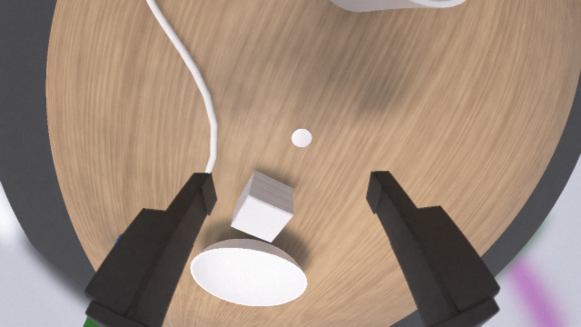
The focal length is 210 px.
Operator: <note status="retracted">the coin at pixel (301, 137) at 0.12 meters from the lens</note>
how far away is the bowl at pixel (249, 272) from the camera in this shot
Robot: 0.287 meters
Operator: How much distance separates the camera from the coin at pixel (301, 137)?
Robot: 0.19 meters
